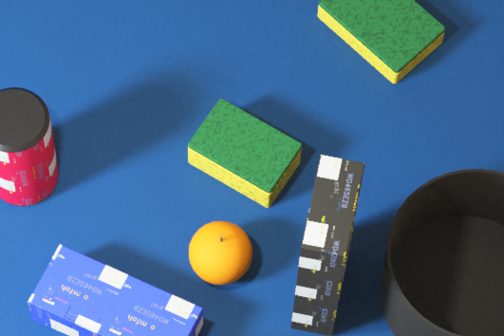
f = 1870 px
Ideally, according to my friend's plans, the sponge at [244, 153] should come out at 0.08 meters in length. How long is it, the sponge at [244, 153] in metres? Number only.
0.1

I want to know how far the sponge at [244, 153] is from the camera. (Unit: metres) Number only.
1.78

